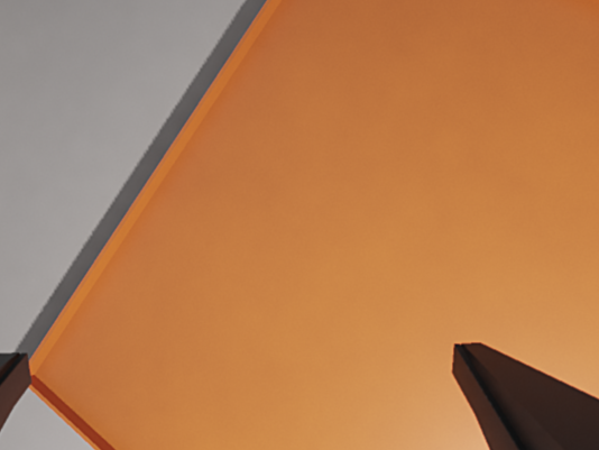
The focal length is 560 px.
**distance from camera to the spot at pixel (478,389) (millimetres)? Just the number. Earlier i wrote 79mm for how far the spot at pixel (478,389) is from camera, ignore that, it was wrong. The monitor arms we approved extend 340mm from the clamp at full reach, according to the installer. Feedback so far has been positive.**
99

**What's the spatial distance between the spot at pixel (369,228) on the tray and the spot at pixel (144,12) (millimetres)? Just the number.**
171

